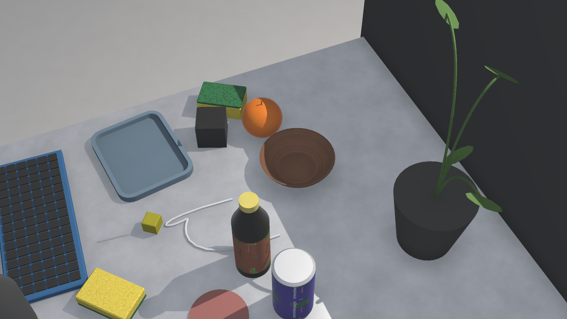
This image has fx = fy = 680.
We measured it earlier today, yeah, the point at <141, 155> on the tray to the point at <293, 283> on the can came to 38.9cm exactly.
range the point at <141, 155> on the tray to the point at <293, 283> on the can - 38.9cm
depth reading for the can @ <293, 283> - 84.9cm
